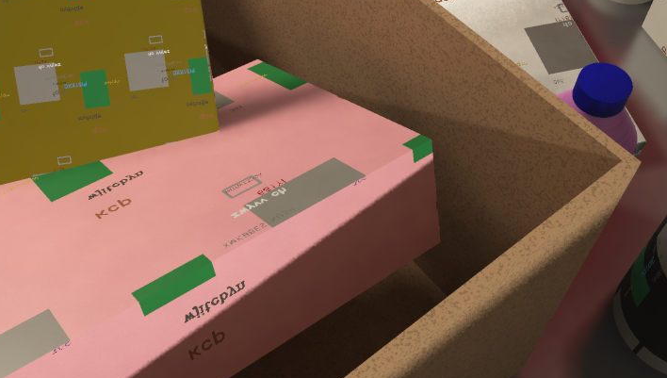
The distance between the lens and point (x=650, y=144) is 22 inches.
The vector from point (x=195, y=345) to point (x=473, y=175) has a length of 7 inches.
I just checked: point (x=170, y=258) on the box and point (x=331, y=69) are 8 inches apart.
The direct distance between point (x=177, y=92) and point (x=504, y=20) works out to 14 inches.
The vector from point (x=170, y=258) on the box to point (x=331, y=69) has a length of 8 inches.
